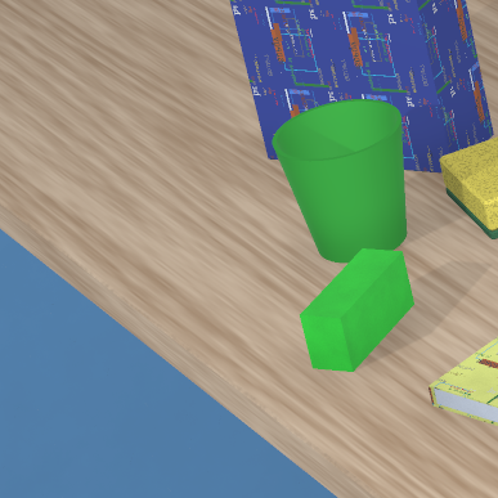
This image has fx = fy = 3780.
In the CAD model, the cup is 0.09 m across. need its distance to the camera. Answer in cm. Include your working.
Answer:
True size ≈ 9.0 cm (given)
Edges: (295, 195), (403, 164)
Size in pixels = √((403 − 295)² + (195 − 164)²) = 112 px
Depth = focal length × true size ÷ size in pixels = 3780 × 9.0 ÷ 112 = 303.8 cm
